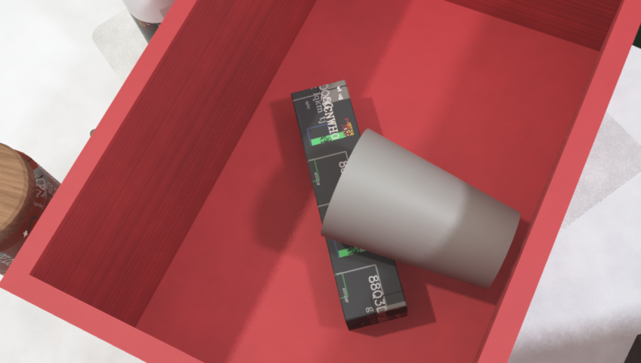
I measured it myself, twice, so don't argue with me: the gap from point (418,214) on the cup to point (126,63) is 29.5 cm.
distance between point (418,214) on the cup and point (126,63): 29.5 cm
